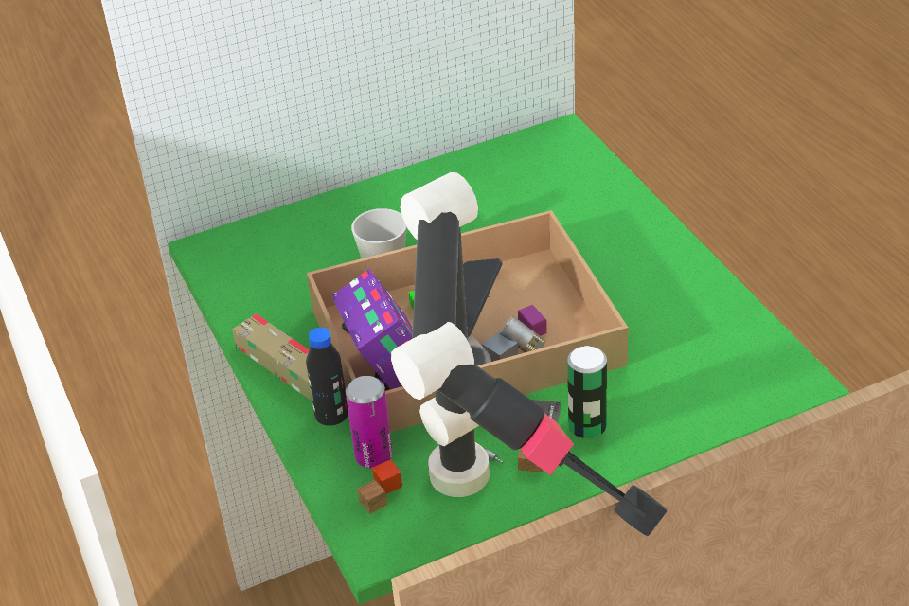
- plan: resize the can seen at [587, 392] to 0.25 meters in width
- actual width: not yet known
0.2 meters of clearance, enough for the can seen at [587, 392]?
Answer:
Yes.
